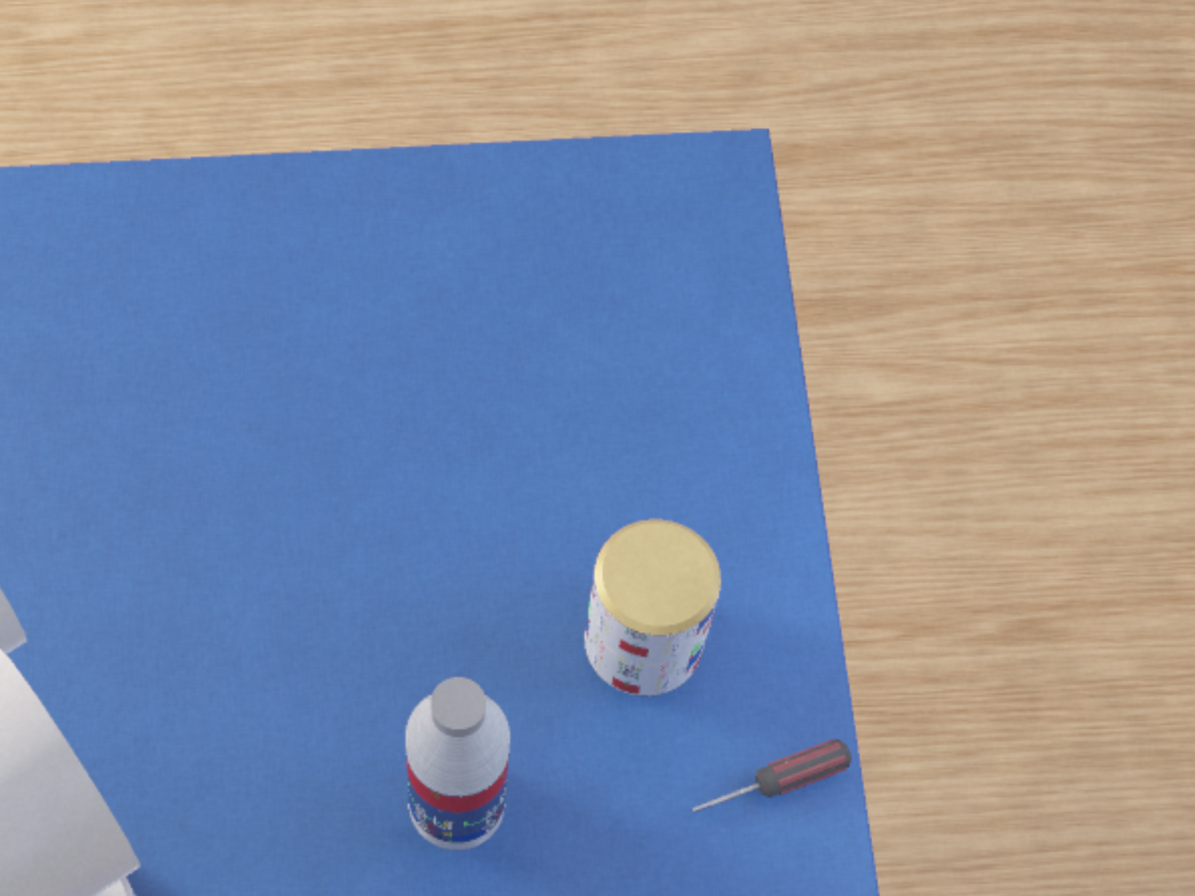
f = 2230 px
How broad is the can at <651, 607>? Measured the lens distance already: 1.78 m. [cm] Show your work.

Distance ≈ 178.0 cm (given)
Edge pixels: (591, 595), (710, 619)
Size in pixels = sqrt((710 - 591)^2 + (619 - 595)^2) = 121 px
True size = distance * size in pixels / focal length = 178.0 * 121 / 2230 = 9.7 cm
